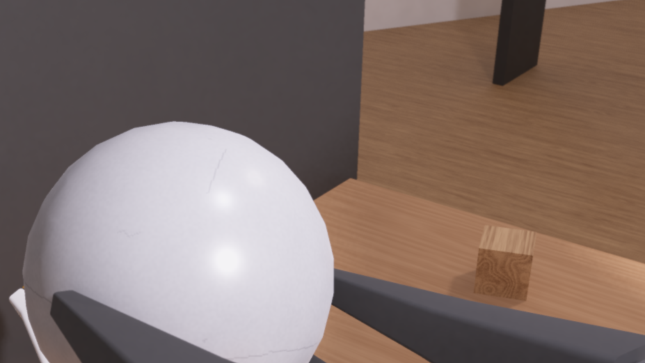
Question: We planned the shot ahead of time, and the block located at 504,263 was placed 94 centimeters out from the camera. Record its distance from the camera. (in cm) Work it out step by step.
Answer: Depth ≈ 94.0 cm (your figure)
So the depth is 94.0 cm.
